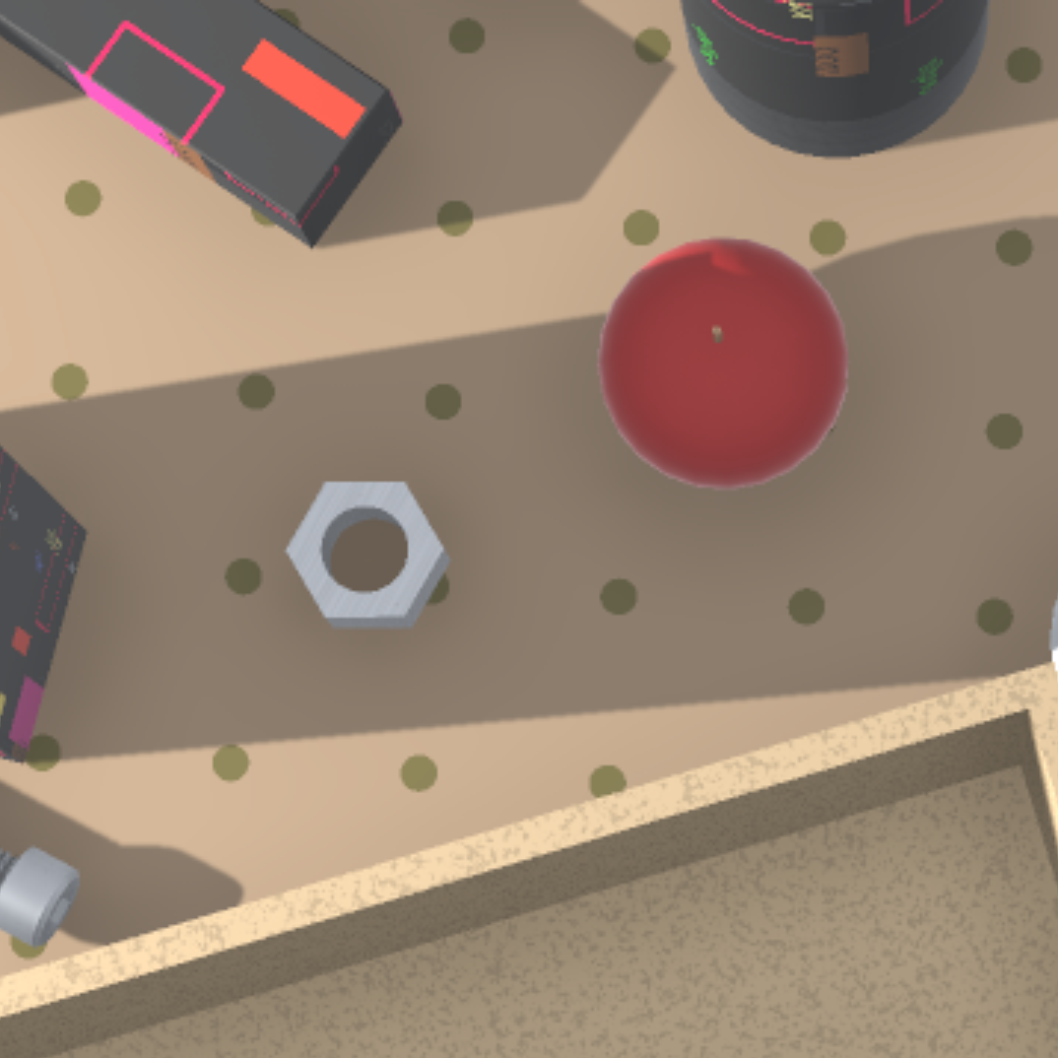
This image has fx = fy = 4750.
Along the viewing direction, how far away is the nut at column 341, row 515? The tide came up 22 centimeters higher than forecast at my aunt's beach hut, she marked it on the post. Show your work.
True size ~ 3.8 cm
Edge pixels: (308, 589), (426, 520)
Size in pixels = sqrt((426 - 308)**2 + (589 - 520)**2) = 137 px
Distance from the camera = focal length * true size / size in pixels = 4750 * 3.8 / 137 = 131.8 cm
